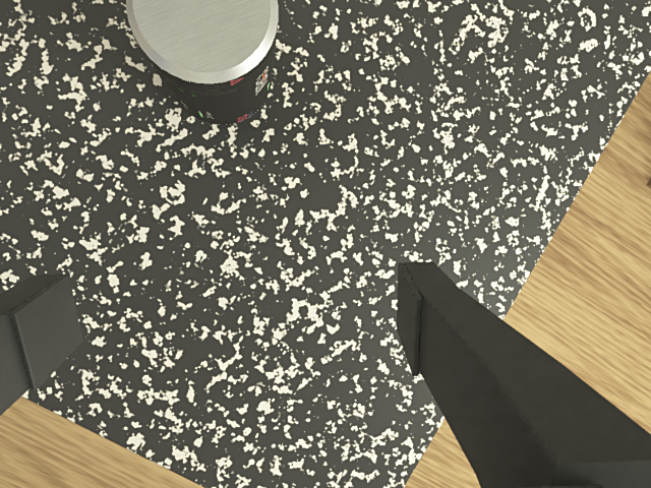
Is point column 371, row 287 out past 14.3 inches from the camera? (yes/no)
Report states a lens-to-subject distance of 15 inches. yes
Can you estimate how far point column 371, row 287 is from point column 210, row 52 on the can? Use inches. 8.6 inches
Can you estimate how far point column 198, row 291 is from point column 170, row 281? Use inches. 0.9 inches
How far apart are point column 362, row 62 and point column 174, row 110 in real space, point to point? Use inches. 6 inches
